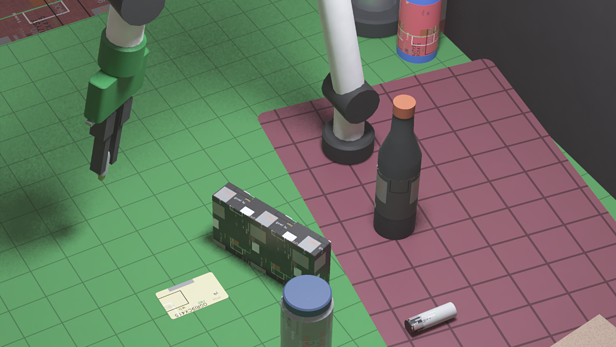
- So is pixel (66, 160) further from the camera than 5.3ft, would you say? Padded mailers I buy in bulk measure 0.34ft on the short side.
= yes
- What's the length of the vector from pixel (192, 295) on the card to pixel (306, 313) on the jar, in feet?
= 0.8
